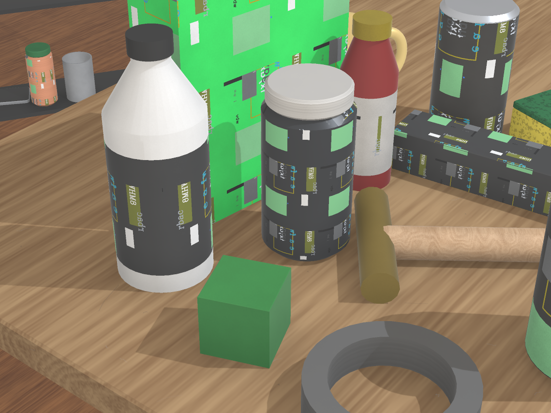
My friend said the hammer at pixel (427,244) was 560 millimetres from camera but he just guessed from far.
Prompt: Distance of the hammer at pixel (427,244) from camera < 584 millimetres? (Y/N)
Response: N

